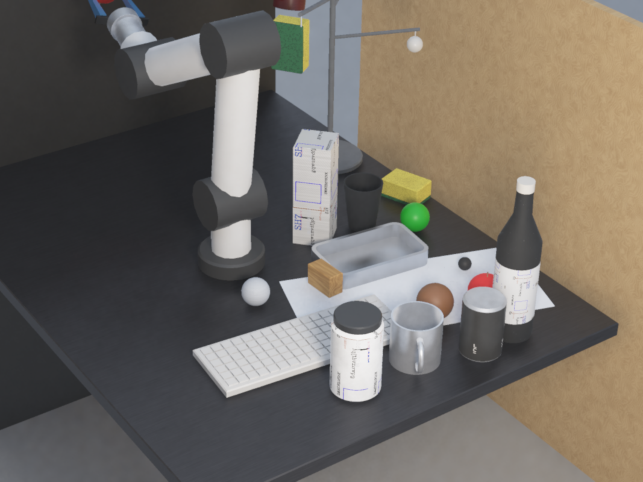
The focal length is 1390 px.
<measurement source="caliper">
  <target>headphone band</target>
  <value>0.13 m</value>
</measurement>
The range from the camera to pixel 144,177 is 2.87 m.
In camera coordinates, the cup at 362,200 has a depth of 2.65 m.
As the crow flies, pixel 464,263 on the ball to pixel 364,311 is 0.42 m.
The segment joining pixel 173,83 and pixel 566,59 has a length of 0.79 m.
